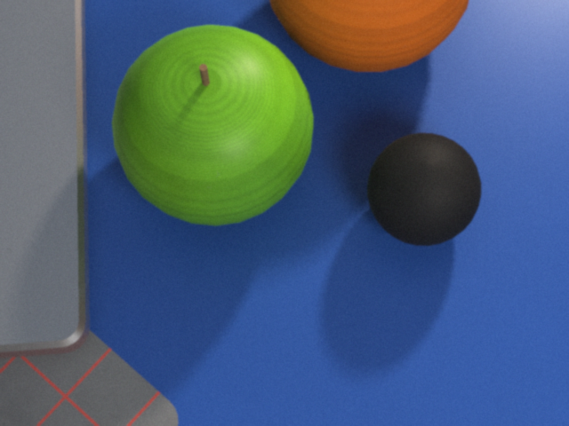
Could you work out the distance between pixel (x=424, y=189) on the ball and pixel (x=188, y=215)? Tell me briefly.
From pixel (x=424, y=189) on the ball to pixel (x=188, y=215) it is 80 mm.
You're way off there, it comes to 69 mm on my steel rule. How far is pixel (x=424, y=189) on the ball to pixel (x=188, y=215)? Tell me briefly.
The direct distance between pixel (x=424, y=189) on the ball and pixel (x=188, y=215) works out to 69 mm.
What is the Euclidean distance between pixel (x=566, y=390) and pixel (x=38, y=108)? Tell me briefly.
Measured point to point, pixel (x=566, y=390) and pixel (x=38, y=108) are 187 mm apart.
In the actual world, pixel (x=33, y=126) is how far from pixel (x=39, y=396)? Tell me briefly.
A straight line from pixel (x=33, y=126) to pixel (x=39, y=396) would be 86 mm long.
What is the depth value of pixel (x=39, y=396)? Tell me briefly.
Pixel (x=39, y=396) sits 340 mm from the camera.
